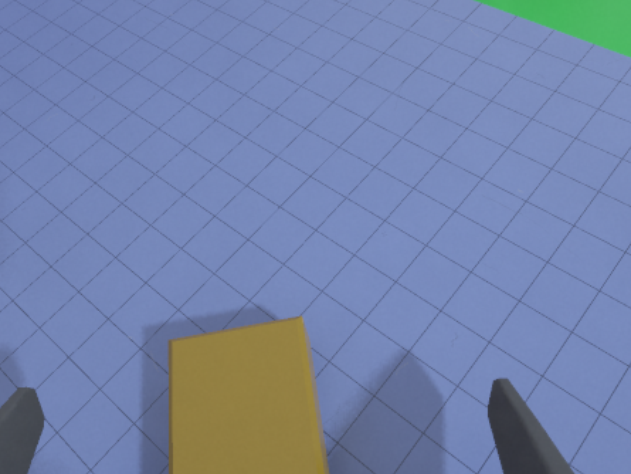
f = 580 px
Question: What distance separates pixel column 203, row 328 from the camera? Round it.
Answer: 16 cm

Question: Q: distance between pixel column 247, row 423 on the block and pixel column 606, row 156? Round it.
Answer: 13 cm

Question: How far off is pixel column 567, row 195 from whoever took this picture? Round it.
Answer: 17 cm

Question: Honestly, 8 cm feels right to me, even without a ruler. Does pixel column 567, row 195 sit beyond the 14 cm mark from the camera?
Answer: Yes

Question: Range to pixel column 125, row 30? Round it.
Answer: 23 cm

